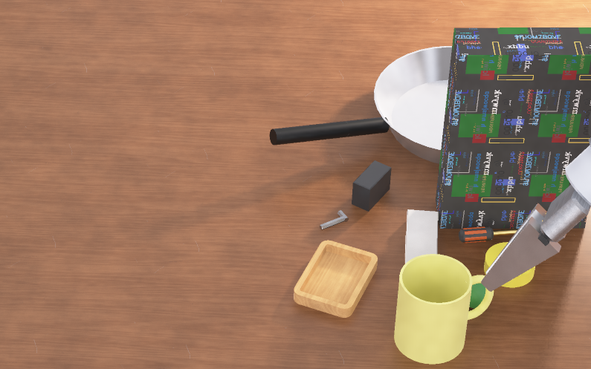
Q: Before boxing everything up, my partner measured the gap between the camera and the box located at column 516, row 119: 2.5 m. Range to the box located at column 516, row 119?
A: 2.5 m.
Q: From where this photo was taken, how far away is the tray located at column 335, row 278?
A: 2.54 m.
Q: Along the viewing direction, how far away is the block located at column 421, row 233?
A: 2.59 m.
